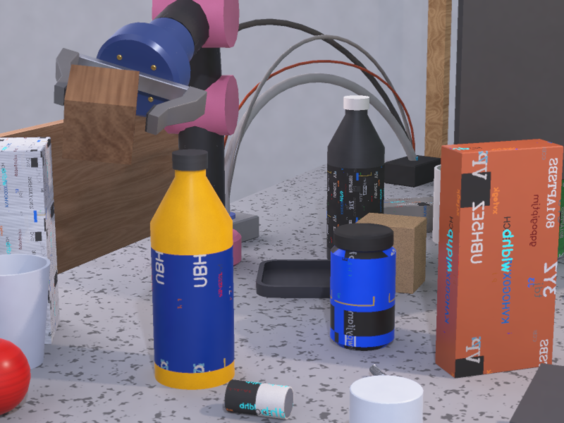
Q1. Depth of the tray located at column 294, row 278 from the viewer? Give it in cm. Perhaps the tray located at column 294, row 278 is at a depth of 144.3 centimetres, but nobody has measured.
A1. approximately 128.6 centimetres

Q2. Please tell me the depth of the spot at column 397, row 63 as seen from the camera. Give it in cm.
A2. approximately 502.7 centimetres

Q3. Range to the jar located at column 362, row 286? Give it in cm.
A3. approximately 104.9 centimetres

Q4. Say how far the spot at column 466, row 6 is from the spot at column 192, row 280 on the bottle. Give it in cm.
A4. approximately 33.4 centimetres

